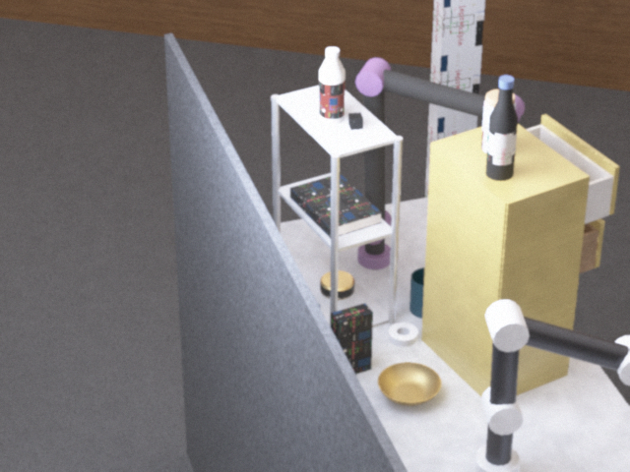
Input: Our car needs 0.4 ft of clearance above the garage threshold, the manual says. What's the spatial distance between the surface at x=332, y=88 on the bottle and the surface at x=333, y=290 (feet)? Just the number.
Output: 1.6
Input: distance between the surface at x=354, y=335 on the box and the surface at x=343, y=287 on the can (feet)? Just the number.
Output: 1
